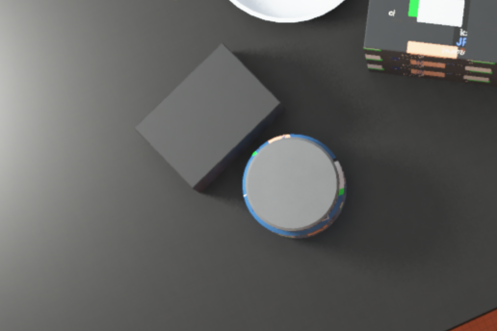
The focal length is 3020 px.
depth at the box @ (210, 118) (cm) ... 242
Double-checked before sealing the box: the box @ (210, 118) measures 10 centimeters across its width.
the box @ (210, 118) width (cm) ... 10
